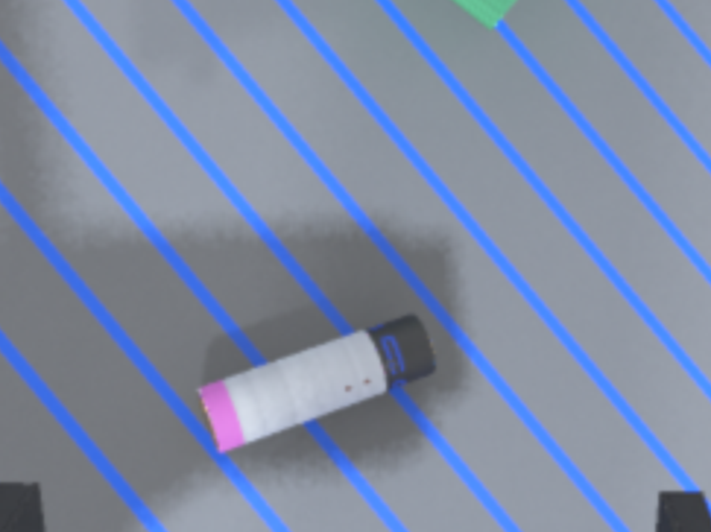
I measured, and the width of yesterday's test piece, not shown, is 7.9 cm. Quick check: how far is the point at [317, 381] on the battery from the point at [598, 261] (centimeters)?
7.8 cm
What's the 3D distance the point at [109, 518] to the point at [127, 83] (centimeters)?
9.7 cm
